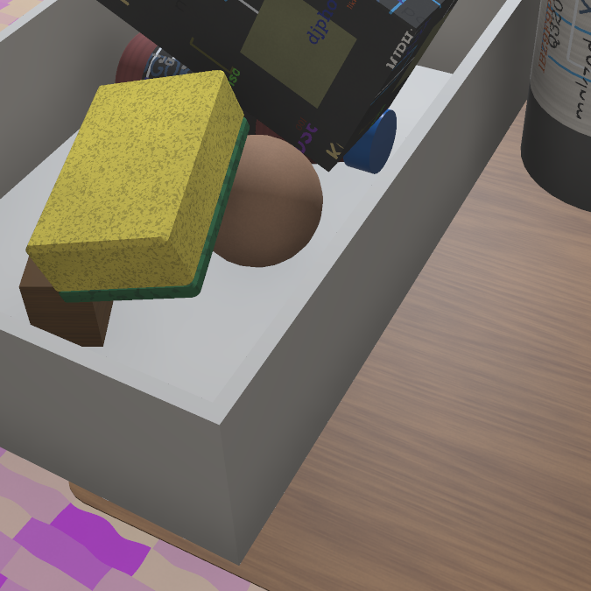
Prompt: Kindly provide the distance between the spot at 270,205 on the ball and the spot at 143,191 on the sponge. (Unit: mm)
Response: 60 mm.

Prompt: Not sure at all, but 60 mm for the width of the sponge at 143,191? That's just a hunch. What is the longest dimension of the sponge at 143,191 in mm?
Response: 92 mm.

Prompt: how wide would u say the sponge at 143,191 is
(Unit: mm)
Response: 63 mm.

